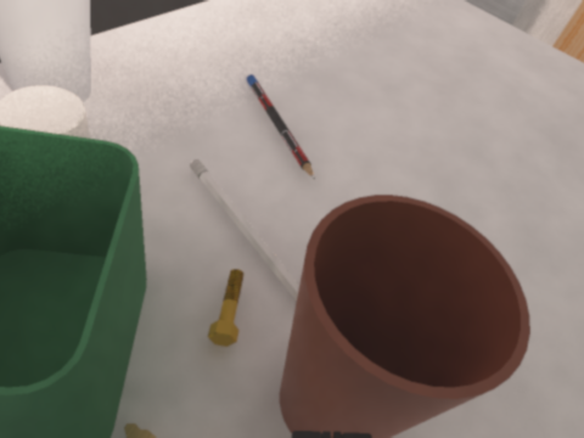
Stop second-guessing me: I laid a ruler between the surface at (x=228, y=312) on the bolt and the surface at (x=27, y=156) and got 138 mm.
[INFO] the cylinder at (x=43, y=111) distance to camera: 332 mm
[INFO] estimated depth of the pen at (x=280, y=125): 418 mm
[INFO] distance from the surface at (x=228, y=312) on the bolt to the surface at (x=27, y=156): 138 mm
